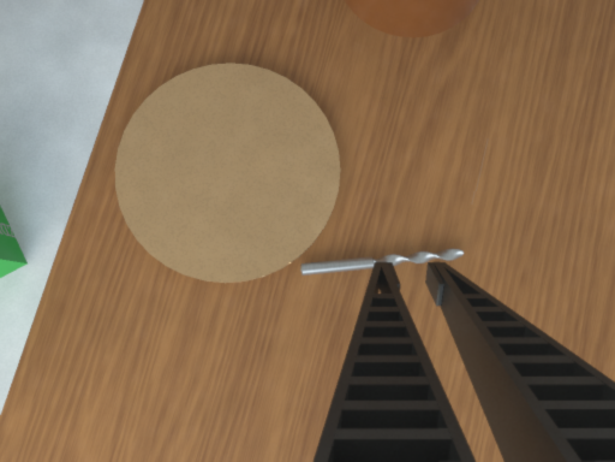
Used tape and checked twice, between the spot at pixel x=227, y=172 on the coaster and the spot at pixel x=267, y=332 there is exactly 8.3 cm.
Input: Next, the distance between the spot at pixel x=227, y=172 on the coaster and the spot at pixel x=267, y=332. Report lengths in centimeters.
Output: 8.3 cm
